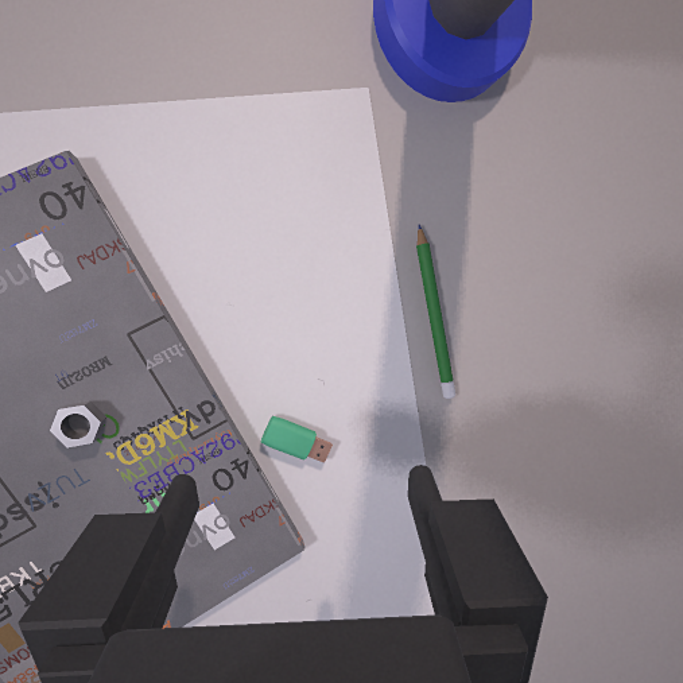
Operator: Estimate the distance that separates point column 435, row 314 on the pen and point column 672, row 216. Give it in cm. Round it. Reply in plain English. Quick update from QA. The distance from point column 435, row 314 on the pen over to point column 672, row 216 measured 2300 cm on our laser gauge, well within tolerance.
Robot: 2300 cm can't be right. It looks like about 20 cm.
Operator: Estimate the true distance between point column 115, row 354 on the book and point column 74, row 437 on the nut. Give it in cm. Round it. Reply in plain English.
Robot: The distance is about 4 cm.
